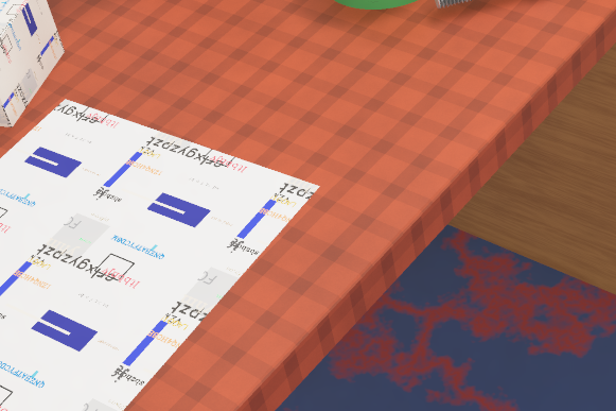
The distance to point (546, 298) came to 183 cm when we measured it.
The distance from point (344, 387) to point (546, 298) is 29 cm.
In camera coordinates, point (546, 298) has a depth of 183 cm.
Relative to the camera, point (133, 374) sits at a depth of 81 cm.
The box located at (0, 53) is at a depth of 98 cm.
